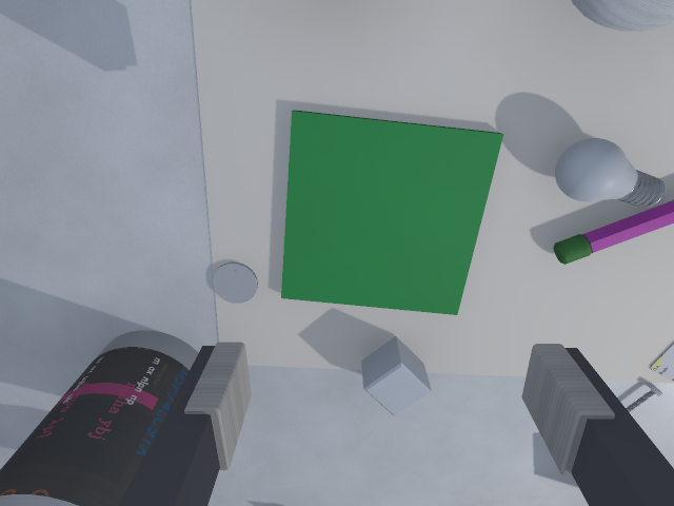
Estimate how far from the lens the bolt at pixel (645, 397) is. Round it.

0.24 m

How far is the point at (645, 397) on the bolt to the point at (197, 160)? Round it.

0.27 m

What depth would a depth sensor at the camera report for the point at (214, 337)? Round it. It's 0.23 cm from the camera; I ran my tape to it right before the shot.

About 0.23 m, going by the photo. Is 0.23 cm a typo?

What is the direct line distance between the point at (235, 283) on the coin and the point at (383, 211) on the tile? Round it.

0.08 m

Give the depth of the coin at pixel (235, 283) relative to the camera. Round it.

0.21 m

